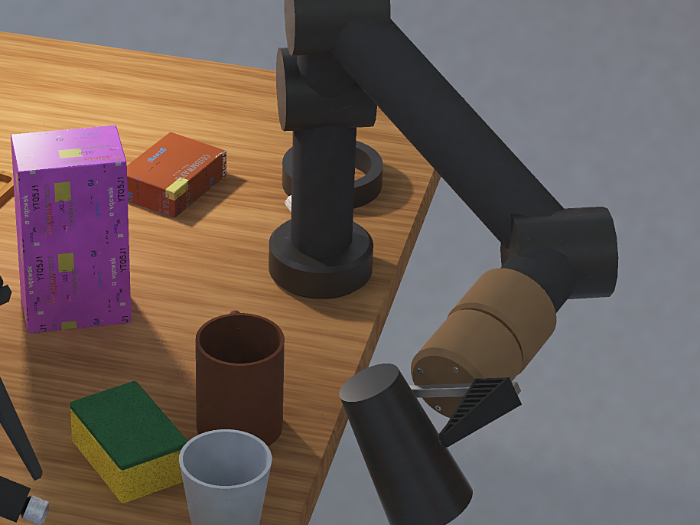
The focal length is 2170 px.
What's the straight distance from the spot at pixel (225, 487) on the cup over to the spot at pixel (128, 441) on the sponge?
approximately 13 centimetres
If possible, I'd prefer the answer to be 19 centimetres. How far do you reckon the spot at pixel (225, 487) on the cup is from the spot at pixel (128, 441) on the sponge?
approximately 13 centimetres
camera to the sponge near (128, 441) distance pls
approximately 172 centimetres
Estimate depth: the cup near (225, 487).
approximately 163 centimetres
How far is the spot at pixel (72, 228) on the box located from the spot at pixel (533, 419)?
approximately 159 centimetres
